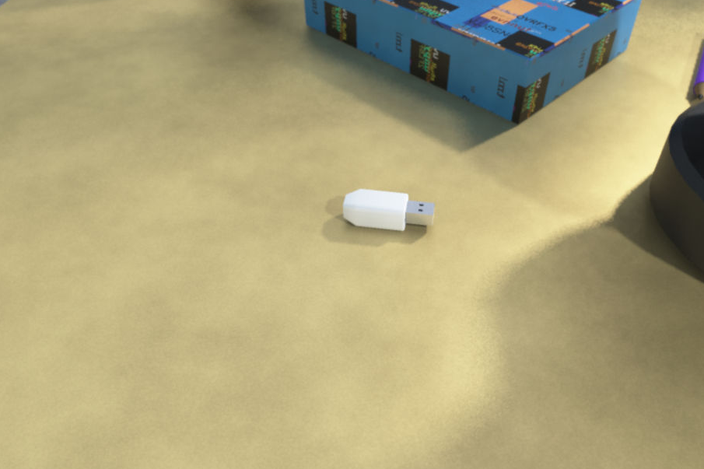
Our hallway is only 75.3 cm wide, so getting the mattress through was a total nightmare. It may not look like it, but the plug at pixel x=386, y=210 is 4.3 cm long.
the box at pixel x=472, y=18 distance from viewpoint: 37.3 cm.
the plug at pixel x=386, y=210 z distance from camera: 28.8 cm.
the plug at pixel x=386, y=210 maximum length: 4.3 cm.
